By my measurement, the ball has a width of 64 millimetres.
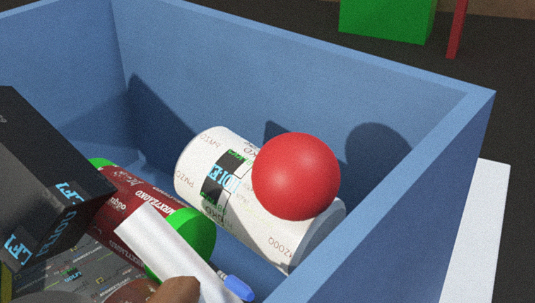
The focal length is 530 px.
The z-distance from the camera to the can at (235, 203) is 438 millimetres.
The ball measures 64 millimetres across.
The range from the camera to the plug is 363 millimetres.
